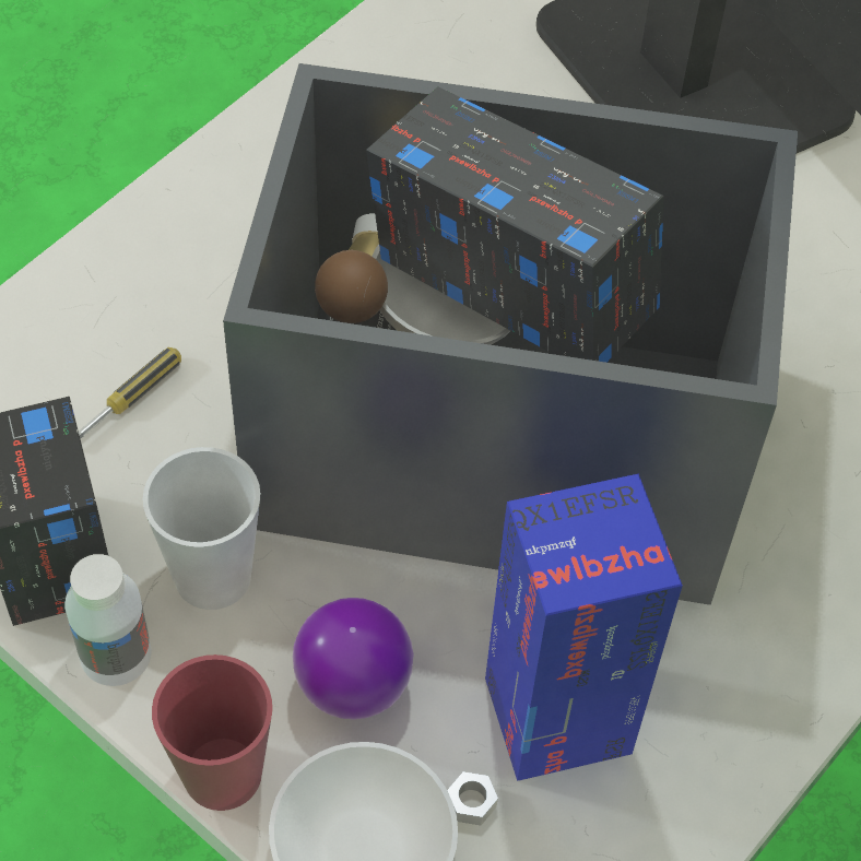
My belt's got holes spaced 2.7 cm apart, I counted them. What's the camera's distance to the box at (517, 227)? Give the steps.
Real span ≈ 10.9 cm
Edges: (473, 309), (554, 143)
Span in the image = √((554 - 473)² + (309 - 143)²) = 185 px
Focal length ≈ 1810 px
Depth = focal length × real span / span in the image = 1810 × 10.9 / 185 = 106.6 cm
